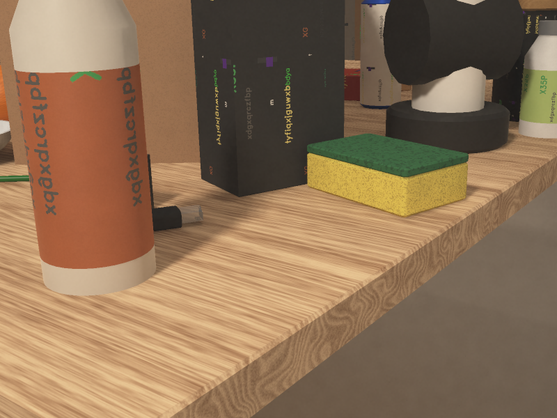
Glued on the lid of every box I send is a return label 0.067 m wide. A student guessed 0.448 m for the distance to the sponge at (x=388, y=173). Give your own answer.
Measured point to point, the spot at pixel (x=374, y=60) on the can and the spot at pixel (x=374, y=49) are 0.013 m apart.
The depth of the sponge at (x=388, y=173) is 0.466 m.
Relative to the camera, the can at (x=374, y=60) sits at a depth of 0.861 m.
